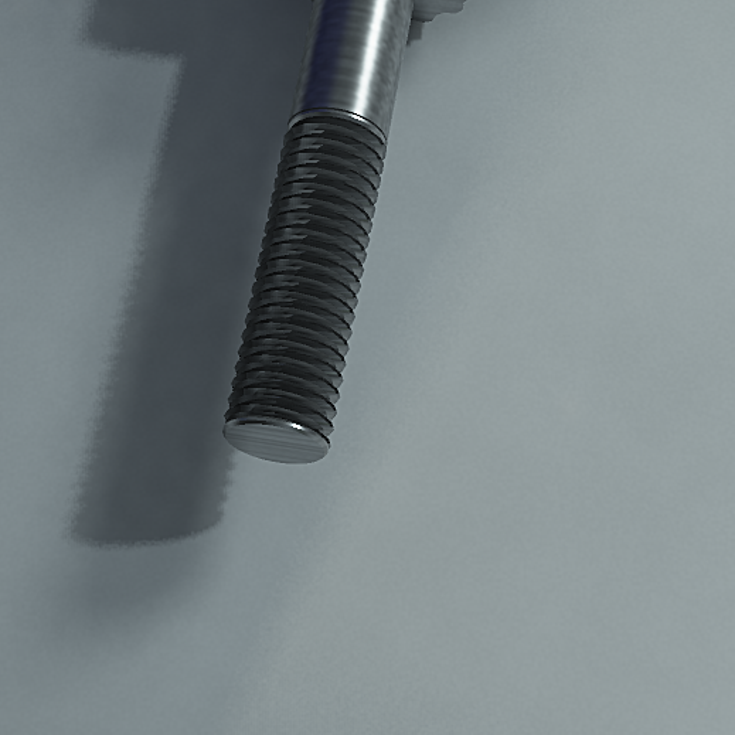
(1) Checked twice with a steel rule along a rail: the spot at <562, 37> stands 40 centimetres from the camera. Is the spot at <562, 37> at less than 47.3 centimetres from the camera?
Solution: yes
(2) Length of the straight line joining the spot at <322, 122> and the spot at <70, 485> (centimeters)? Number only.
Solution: 9.1
